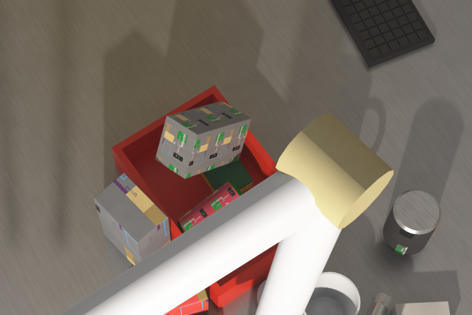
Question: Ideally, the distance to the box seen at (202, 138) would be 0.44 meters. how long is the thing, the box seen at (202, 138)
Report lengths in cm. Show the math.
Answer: Distance ≈ 156.6 cm
Edge pixels: (156, 152), (248, 127)
Apparent span = √((248 − 156)² + (152 − 127)²) = 95 px
Focal length ≈ 1000 px
Real span = distance × apparent span ÷ focal length = 156.6 × 95 ÷ 1000 = 14.9 cm
